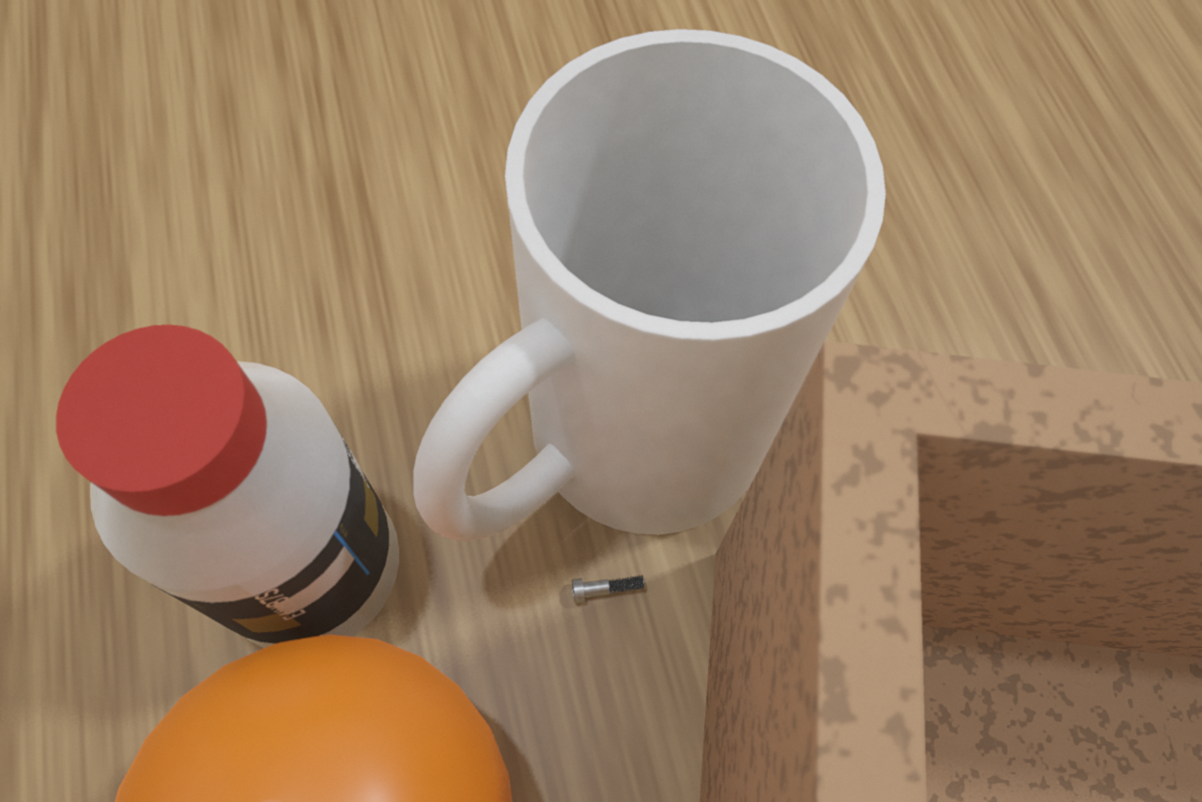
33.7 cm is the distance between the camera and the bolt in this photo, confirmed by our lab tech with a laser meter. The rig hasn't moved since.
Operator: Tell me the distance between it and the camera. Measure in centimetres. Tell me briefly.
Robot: 33.7 cm.
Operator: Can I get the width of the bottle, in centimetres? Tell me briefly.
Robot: 6.4 cm
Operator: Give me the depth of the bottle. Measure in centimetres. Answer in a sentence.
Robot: That's 22.4 cm.
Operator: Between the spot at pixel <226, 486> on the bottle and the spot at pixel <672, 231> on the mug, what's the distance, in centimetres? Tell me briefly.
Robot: Straight line: 17.2 cm.
